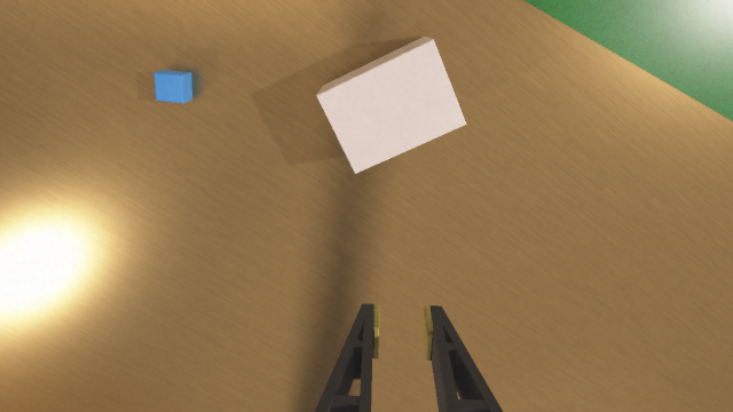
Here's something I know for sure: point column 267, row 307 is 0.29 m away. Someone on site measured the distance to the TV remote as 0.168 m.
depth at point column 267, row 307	0.29 m
